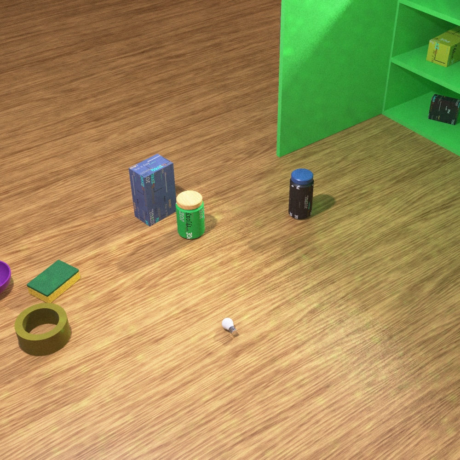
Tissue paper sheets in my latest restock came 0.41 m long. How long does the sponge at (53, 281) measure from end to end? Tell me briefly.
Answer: It's 0.11 m long.
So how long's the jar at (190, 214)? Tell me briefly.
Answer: 0.12 m end to end.
